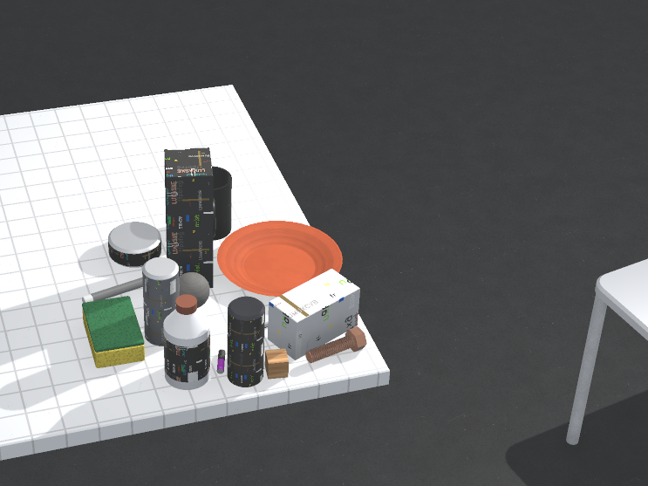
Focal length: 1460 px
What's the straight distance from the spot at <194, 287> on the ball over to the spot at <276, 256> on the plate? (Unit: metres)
about 0.19 m
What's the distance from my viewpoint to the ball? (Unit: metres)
about 2.23 m
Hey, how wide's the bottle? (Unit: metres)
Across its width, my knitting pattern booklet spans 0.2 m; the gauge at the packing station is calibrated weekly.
about 0.06 m
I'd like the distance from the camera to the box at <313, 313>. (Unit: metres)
about 2.15 m
